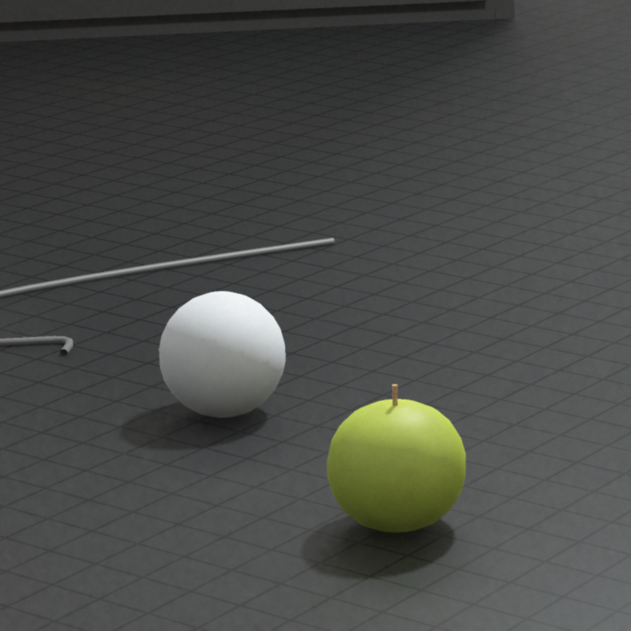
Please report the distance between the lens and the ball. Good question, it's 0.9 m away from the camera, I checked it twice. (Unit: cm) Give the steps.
Distance from the camera = 90.0 cm (from the question)
No estimate is needed, so the answer is 90.0 cm.
